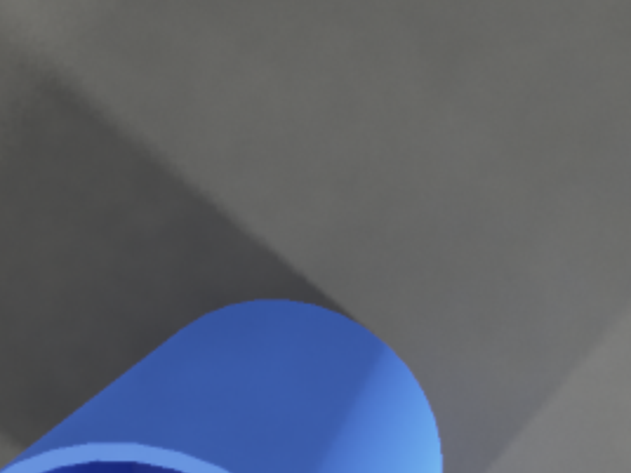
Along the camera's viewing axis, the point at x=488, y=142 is 28 cm out.
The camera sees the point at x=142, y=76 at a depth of 30 cm.
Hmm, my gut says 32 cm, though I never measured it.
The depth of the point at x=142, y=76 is 30 cm.
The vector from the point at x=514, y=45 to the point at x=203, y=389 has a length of 12 cm.
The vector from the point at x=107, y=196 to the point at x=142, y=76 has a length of 3 cm.
